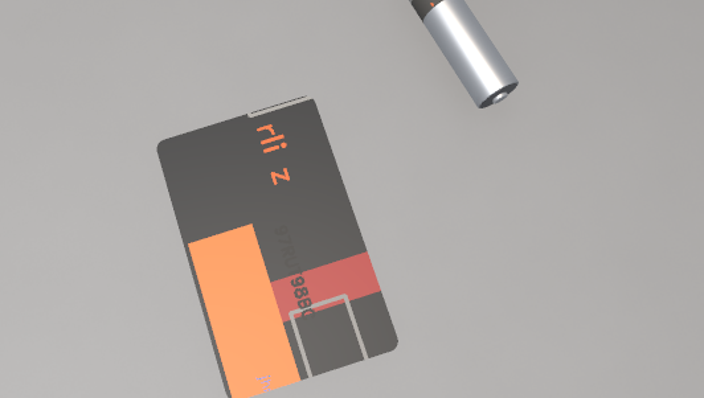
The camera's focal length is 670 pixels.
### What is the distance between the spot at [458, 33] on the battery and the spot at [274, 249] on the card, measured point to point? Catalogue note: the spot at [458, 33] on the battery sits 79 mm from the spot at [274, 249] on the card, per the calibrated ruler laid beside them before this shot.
I get 79 mm.

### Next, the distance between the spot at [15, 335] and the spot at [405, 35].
I get 142 mm.

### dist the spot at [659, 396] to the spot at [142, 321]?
It comes to 139 mm.

